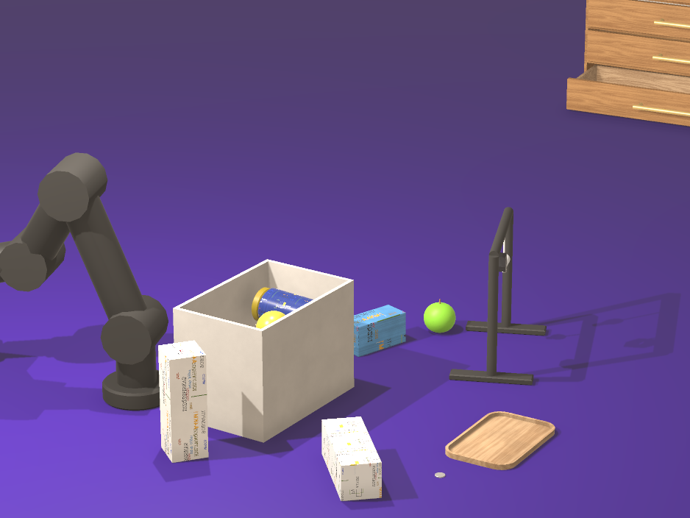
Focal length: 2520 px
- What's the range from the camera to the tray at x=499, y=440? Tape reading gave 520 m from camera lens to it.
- It looks closer to 4.6 m, so I'd double-check that 520 m.
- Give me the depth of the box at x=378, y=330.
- 4.99 m
